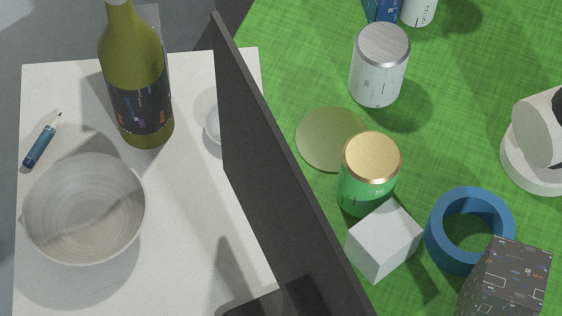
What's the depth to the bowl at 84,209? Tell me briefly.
Maybe 1124 mm.
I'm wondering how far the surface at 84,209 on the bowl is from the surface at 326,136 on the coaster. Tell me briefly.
Around 337 mm.
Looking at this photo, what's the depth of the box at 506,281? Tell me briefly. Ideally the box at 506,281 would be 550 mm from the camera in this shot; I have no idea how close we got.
Maybe 902 mm.
